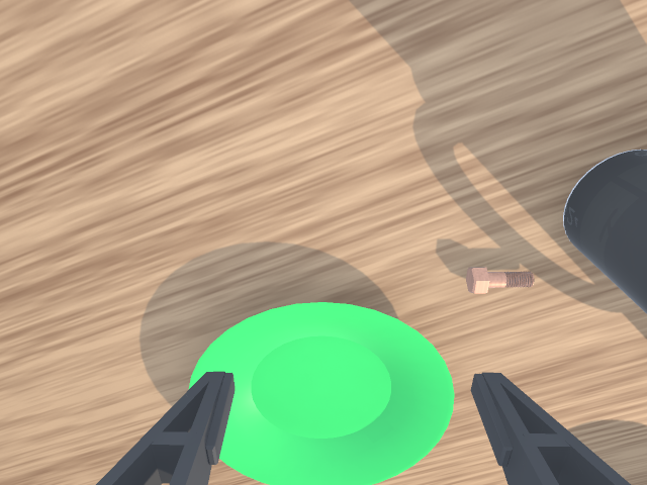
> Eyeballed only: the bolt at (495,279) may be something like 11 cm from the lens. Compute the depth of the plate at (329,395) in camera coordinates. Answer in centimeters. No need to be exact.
26 cm.
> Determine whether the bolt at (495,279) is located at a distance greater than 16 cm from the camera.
Yes.
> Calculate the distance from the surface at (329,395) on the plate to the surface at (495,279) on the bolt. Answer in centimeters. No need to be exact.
12 cm.
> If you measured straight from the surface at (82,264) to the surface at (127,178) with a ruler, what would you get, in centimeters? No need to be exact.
5 cm.
